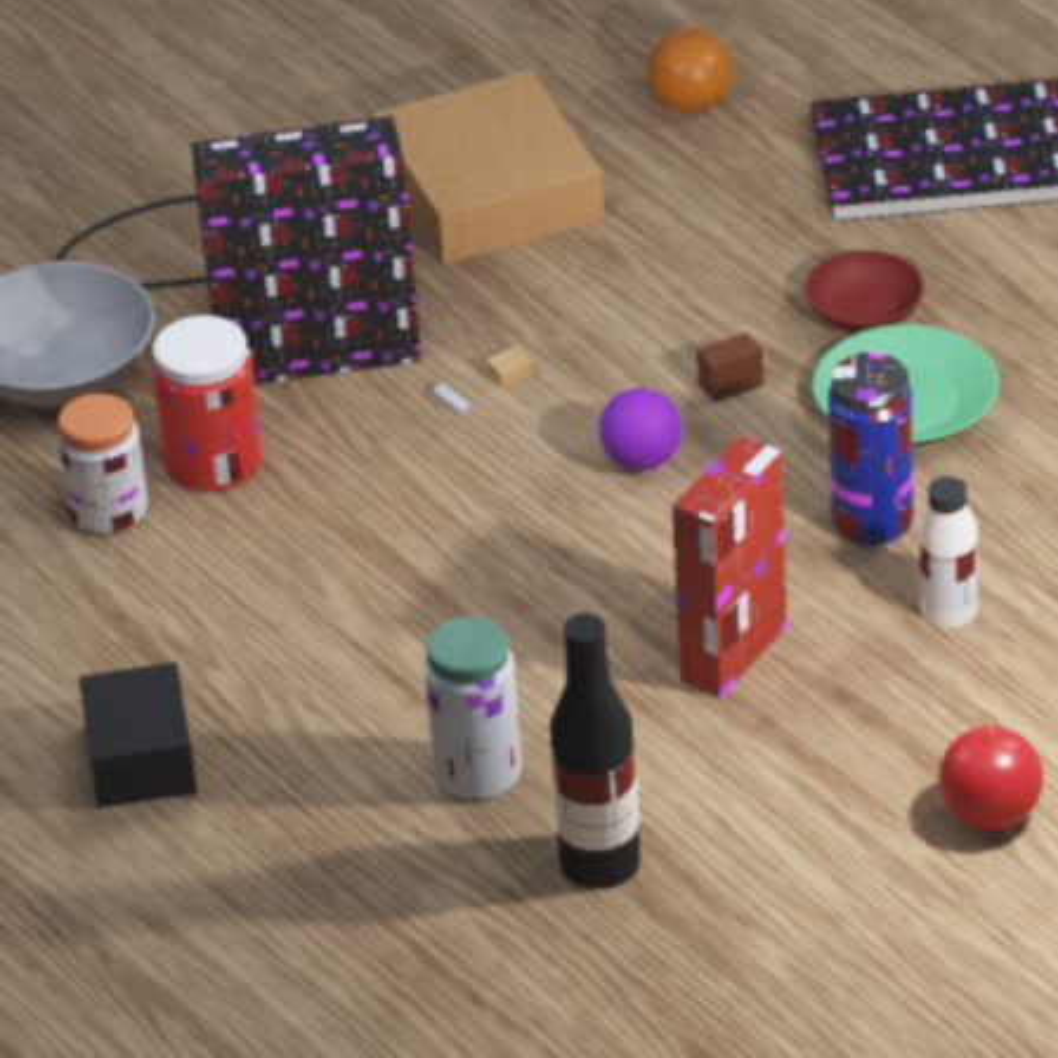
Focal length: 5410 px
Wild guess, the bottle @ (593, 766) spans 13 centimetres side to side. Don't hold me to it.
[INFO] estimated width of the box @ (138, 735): 8 centimetres.
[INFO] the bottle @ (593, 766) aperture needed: 6 centimetres.
